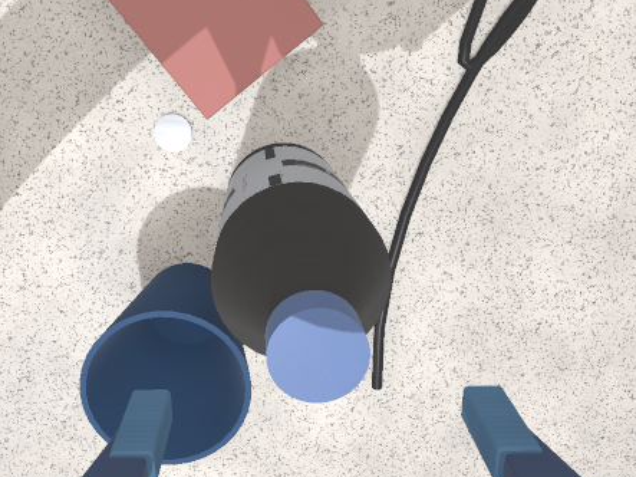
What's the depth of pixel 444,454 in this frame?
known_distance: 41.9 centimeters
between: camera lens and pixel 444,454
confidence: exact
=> The stated value is 41.9 centimeters.
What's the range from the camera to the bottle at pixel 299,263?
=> It's 19 centimeters away.
